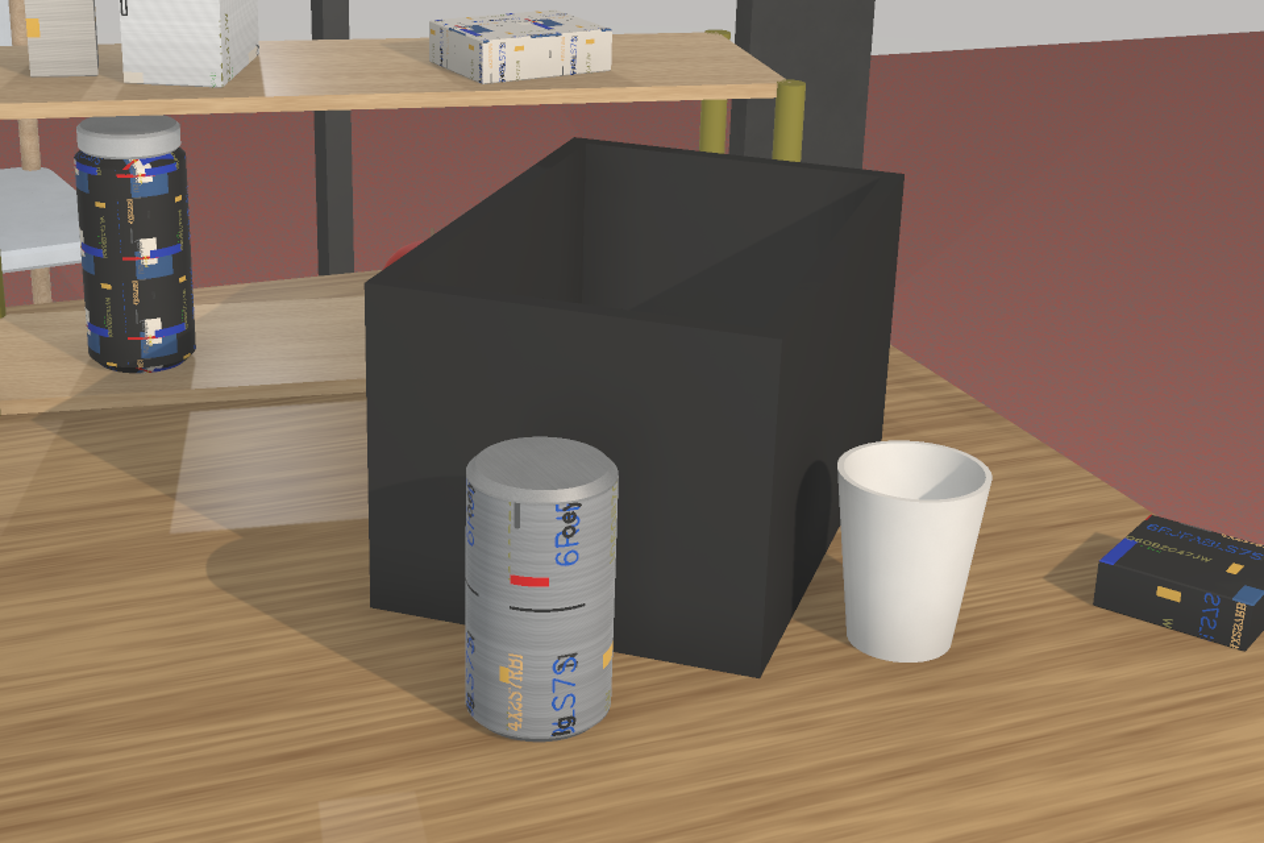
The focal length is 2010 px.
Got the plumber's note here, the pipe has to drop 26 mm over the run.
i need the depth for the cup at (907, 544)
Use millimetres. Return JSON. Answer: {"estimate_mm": 932}
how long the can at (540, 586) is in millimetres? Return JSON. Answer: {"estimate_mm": 133}
